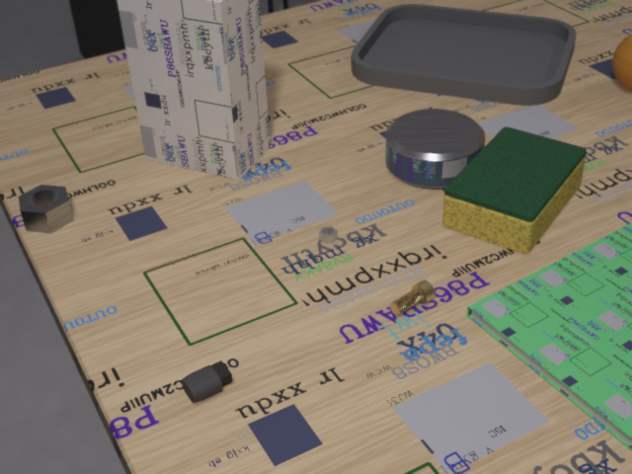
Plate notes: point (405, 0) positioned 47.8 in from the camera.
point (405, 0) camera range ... 47.8 in.
